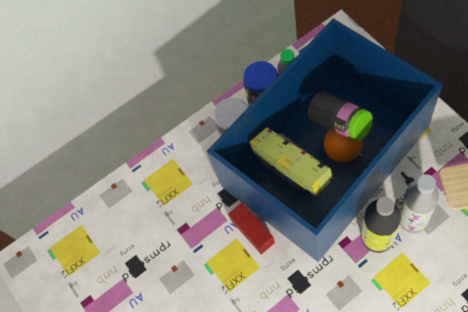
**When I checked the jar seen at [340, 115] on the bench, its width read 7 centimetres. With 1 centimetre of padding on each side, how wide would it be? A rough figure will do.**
9 centimetres

